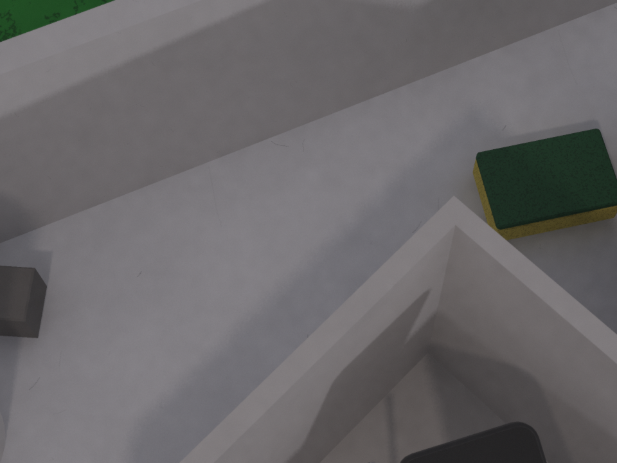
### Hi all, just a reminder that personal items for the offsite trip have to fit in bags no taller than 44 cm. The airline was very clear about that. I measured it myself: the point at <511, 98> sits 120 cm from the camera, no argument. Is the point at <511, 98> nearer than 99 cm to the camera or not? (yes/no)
No

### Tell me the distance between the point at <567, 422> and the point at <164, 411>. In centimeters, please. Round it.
36 cm

